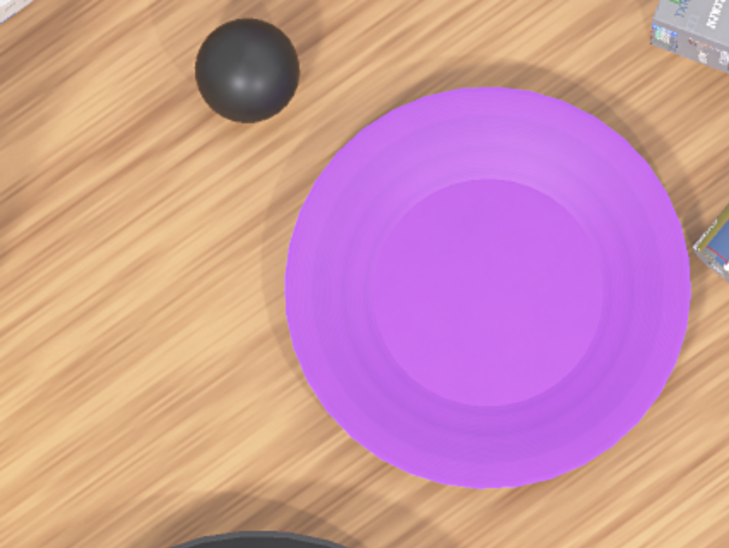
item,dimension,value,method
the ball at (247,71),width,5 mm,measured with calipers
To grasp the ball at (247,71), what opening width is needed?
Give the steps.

5 mm can't be right, so I'll go by the picture.
Depth: about 238.0 cm
Endpoints: (195, 71), (298, 71)
Apparent size = 298 - 195 = 103 px
Focal length: about 4800 px
Physical size = depth * apparent size / focal length = 238.0 * 103 / 4800 = 5.1 cm
